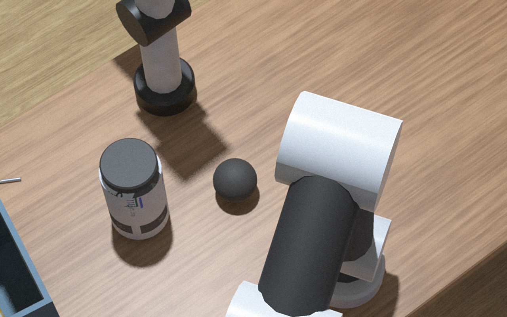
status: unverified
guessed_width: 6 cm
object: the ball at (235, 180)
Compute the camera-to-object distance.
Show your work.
Real size ≈ 5.6 cm
Opposite edges: (212, 180), (257, 180)
Apparent size = 257 - 212 = 45 px
Focal length ≈ 1110 px
Distance = focal length × real size / apparent size = 1110 × 5.6 / 45 = 138.1 cm
